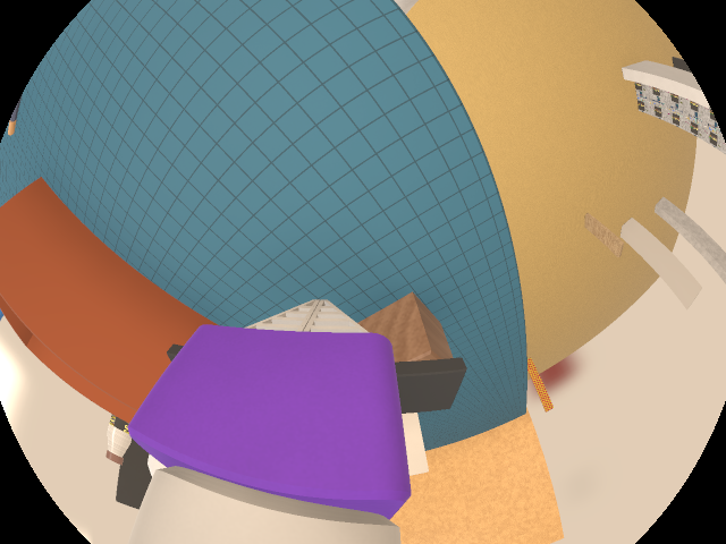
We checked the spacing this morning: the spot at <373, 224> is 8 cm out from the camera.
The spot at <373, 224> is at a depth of 8 cm.
